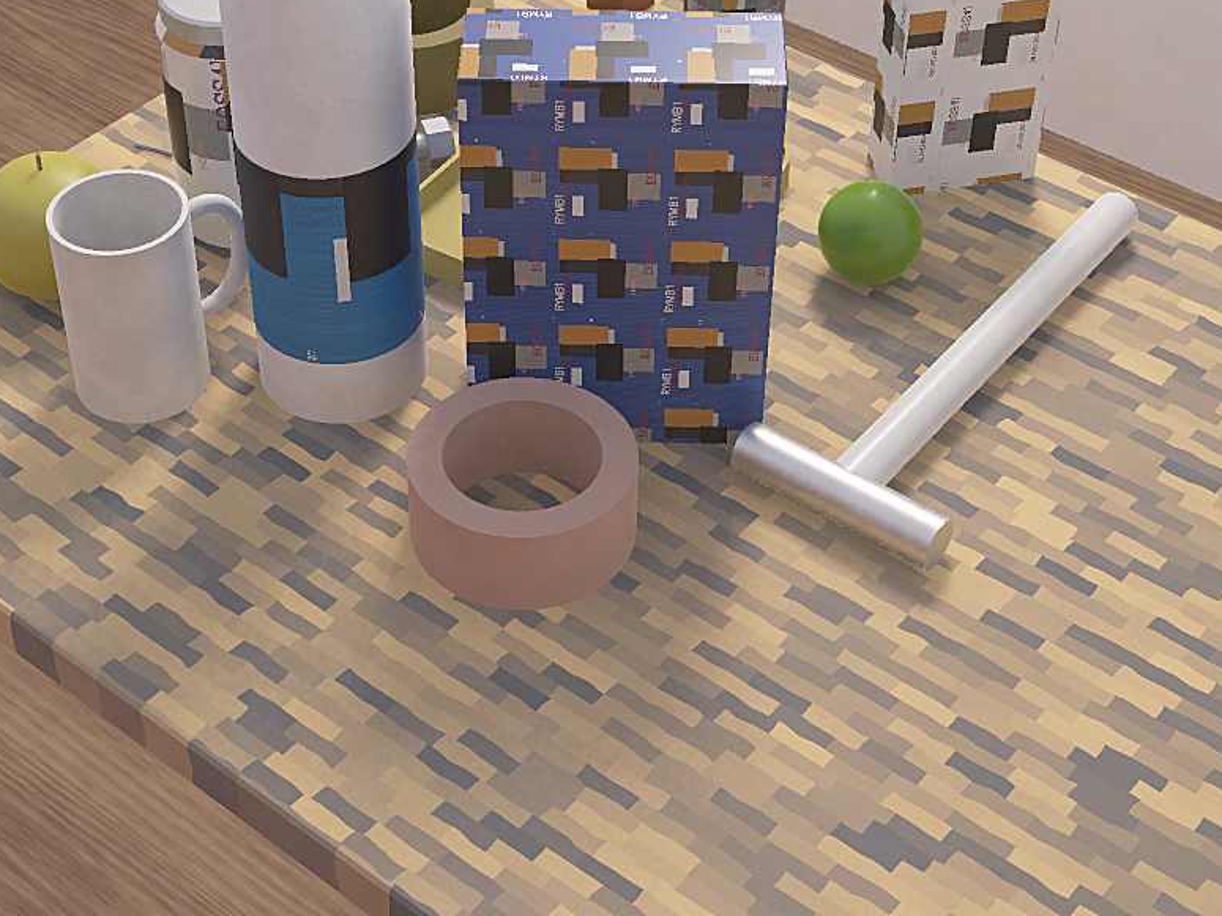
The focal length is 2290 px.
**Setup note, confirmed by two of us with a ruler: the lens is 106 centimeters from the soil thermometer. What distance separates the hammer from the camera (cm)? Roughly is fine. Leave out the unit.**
114

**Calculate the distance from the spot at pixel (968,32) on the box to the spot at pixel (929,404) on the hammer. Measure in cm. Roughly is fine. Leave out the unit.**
23

